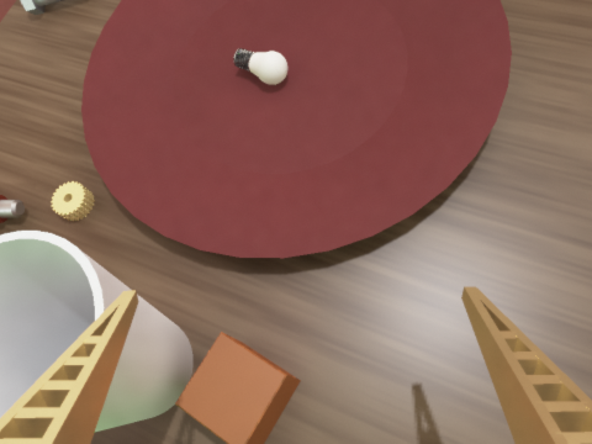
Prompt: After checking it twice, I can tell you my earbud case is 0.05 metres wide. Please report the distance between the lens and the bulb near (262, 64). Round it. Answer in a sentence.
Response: It's roughly 0.29 metres from the lens.

